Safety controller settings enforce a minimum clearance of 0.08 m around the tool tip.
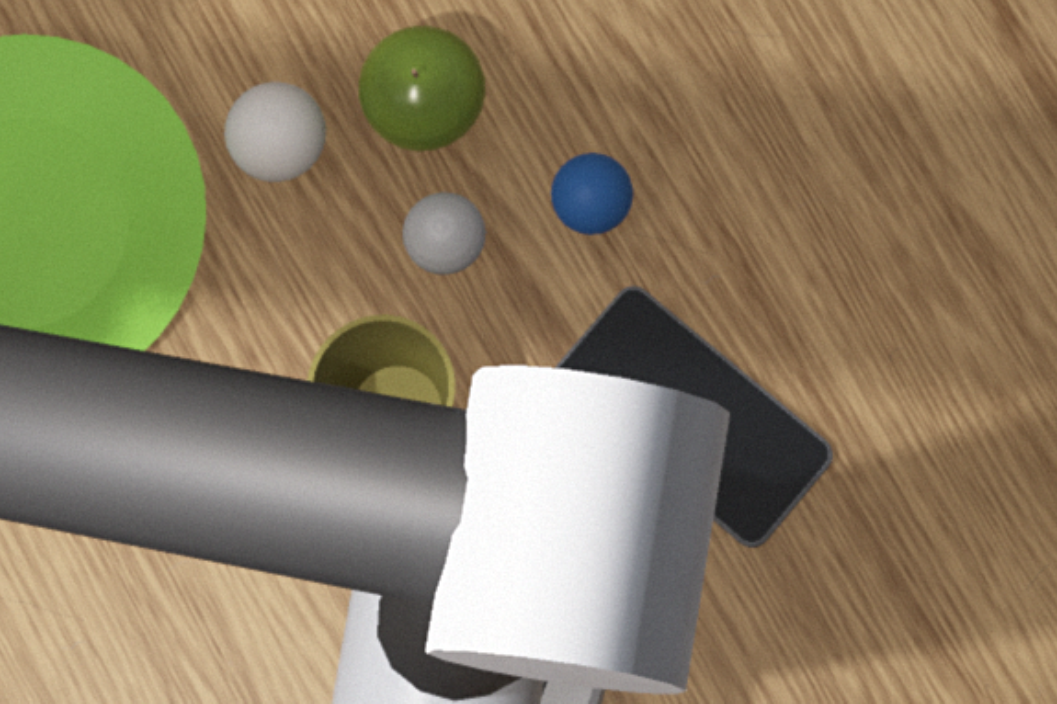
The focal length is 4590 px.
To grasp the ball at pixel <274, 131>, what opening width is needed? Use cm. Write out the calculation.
Distance: about 237.3 cm
Endpoints: (225, 132), (324, 132)
Apparent span = 324 - 225 = 99 px
True span = distance * apparent span / focal length = 237.3 * 99 / 4590 = 5.1 cm
